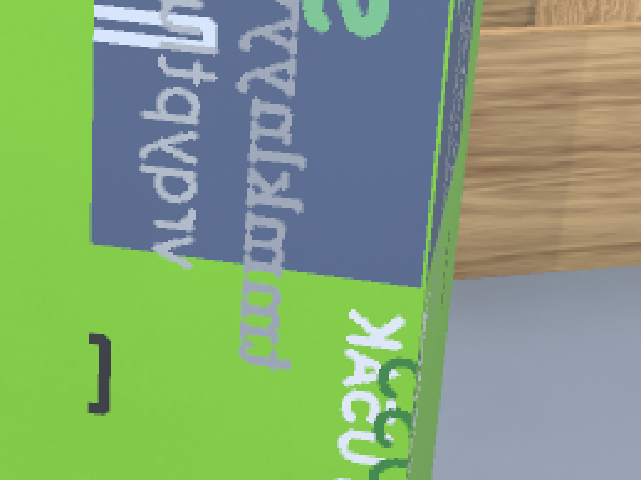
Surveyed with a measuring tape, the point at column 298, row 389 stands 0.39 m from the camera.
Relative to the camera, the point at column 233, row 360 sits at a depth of 0.389 m.
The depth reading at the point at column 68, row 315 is 0.391 m.
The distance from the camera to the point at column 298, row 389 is 0.39 m.
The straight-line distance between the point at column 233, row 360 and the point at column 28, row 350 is 0.039 m.
